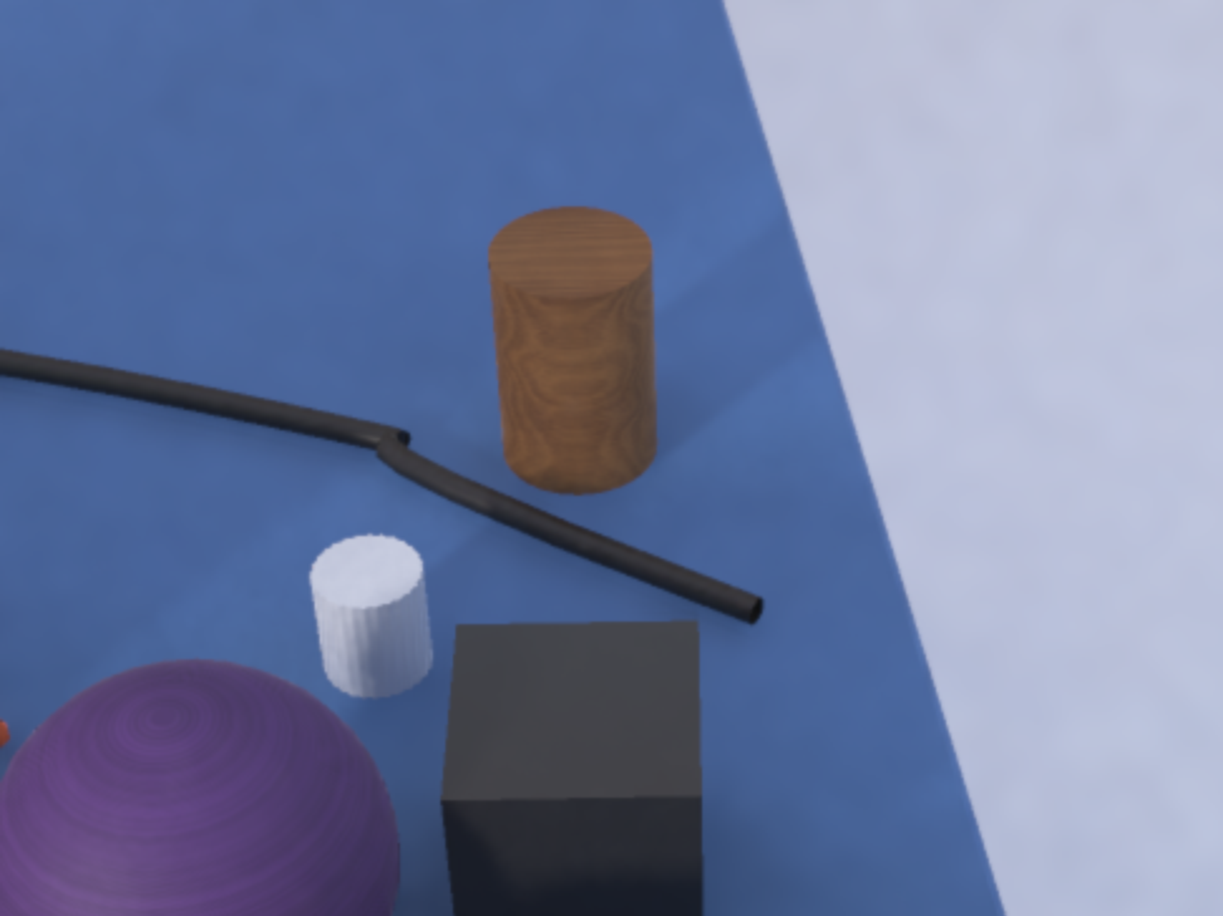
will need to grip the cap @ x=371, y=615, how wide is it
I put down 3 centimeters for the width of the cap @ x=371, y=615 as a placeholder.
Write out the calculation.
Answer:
Distance ≈ 47.4 cm
Edge pixels: (317, 624), (426, 609)
Size in the image = √((426 - 317)² + (624 - 609)²) = 110 px
Focal length ≈ 2470 px
Actual size = distance · size in the image / focal length = 47.4 · 110 / 2470 = 2.1 cm
